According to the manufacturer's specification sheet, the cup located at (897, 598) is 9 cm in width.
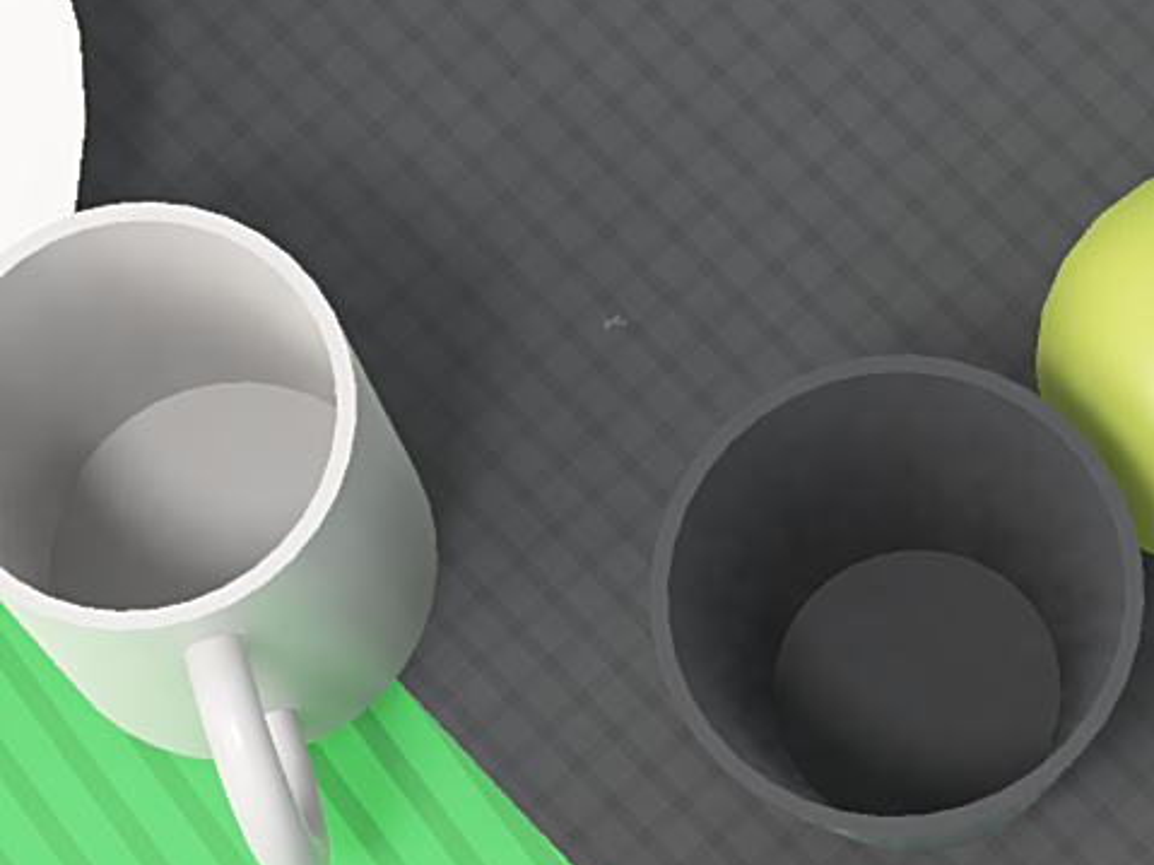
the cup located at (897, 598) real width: 9 cm
